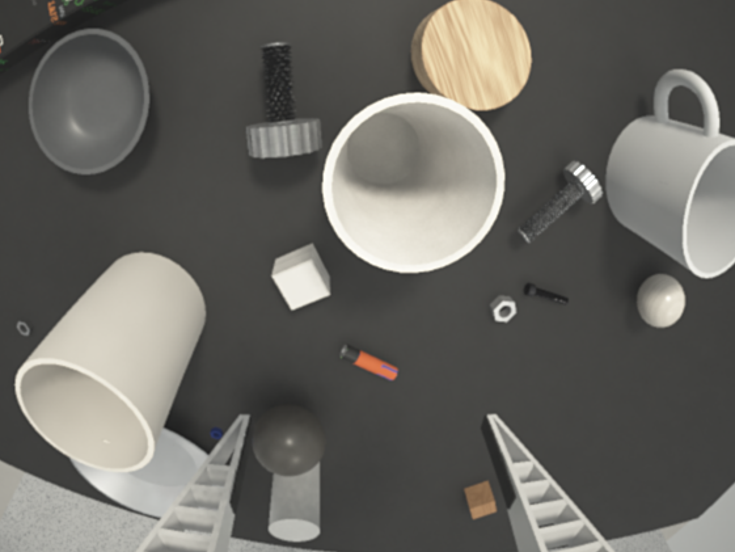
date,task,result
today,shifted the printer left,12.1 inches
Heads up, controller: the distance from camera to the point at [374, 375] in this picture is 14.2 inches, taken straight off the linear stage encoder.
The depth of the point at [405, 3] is 8.9 inches.
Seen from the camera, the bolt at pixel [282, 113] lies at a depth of 8.8 inches.
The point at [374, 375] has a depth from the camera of 14.2 inches.
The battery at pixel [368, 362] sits 13.3 inches from the camera.
